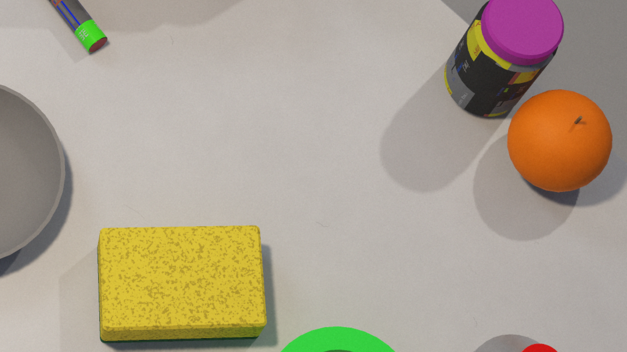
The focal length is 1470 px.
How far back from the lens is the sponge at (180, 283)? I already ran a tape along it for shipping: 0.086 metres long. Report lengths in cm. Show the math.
Physical size = 8.6 cm (as stated)
Endpoints: (98, 285), (263, 281)
Apparent size = √((263 − 98)² + (285 − 281)²) = 165 px
Depth = focal length × physical size / apparent size = 1470 × 8.6 / 165 = 76.6 cm
